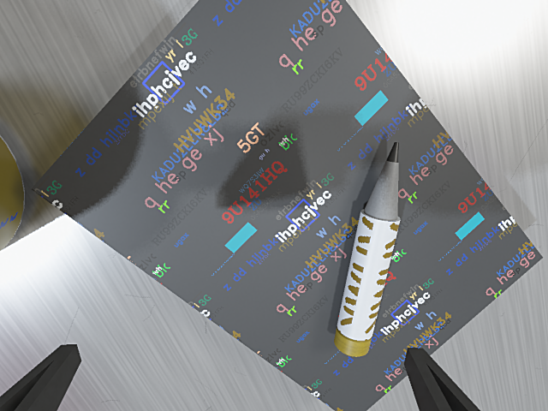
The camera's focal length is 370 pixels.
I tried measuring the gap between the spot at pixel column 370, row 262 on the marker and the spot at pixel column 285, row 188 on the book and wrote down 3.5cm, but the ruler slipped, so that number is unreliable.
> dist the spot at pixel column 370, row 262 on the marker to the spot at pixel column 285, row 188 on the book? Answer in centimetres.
4.1
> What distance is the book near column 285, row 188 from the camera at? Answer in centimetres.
13.6
